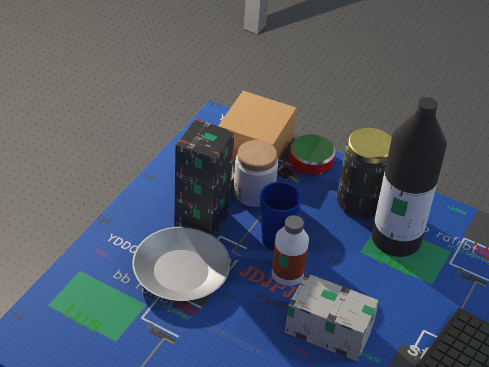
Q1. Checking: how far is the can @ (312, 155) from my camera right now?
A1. roughly 6.2 feet

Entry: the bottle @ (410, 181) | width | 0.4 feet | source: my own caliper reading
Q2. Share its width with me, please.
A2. 0.4 feet

